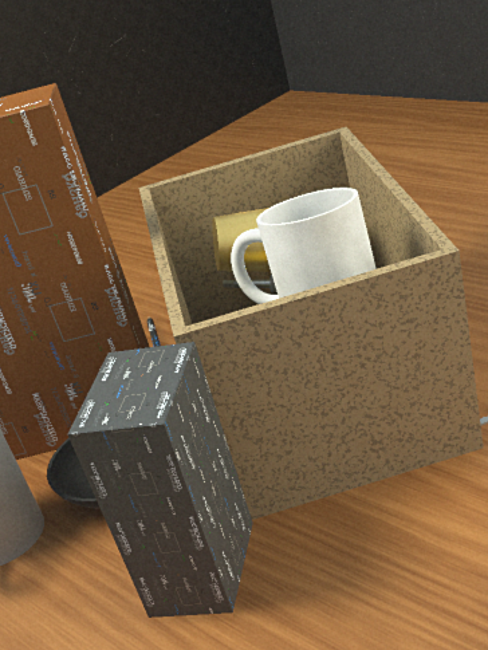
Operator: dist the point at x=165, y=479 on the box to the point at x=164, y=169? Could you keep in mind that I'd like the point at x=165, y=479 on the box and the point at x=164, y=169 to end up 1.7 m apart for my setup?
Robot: 0.94 m.
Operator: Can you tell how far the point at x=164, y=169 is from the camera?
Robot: 1.468 m.
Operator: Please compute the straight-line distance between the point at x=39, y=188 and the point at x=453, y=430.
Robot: 0.367 m.
